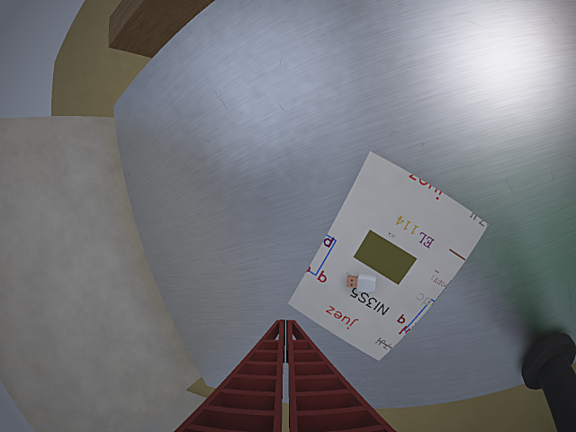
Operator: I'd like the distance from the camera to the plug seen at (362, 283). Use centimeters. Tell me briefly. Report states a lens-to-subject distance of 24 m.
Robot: 24 m can't be right. It looks like about 23.8 centimeters.
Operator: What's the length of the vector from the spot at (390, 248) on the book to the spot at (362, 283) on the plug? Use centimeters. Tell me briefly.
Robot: About 4.4 centimeters.
